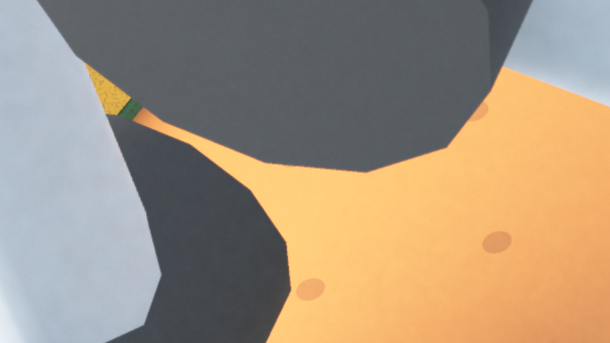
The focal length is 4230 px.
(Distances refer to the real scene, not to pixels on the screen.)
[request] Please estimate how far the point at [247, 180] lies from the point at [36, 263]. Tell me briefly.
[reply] 263 millimetres or so.
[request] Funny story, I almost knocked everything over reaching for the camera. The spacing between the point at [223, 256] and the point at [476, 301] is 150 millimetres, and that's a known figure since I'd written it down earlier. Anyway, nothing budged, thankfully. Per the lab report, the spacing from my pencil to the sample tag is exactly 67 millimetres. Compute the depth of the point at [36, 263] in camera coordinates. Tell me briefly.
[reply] The camera is 892 millimetres from the point at [36, 263].
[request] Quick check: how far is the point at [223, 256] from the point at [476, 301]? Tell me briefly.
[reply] It's 150 millimetres.
